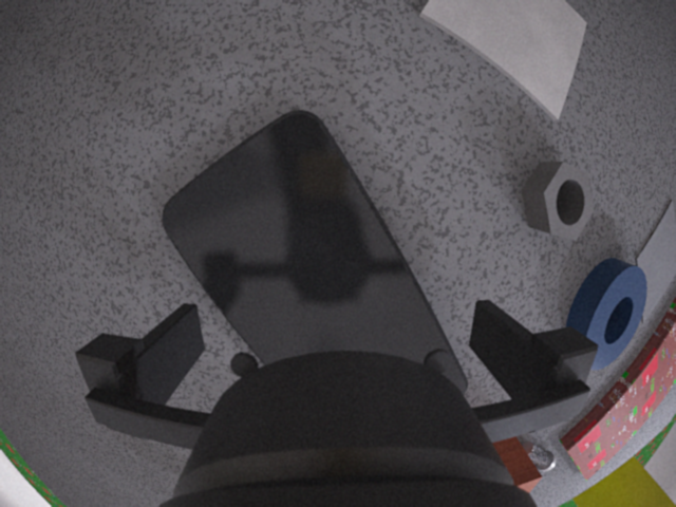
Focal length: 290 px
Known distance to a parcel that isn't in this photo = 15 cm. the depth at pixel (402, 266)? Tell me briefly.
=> It's roughly 11.2 cm from the lens.
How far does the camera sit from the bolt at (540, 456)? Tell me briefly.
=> Roughly 15.1 cm from the viewpoint.
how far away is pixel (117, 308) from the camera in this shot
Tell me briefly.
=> I'd say 12 cm.
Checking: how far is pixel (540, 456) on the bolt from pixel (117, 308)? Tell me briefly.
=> I get 30.2 cm.
